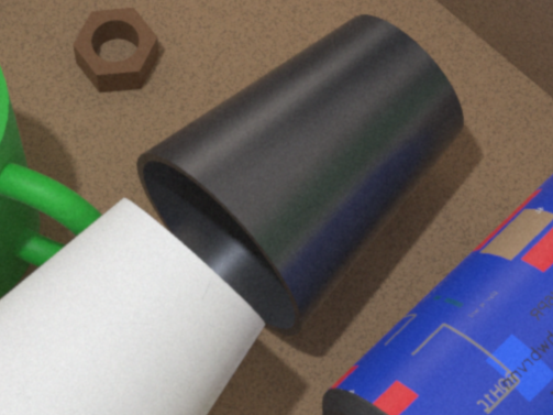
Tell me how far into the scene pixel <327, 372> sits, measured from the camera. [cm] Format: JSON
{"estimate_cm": 51.9}

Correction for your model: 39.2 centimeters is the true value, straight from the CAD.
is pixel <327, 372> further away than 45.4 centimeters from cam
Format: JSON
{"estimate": false}

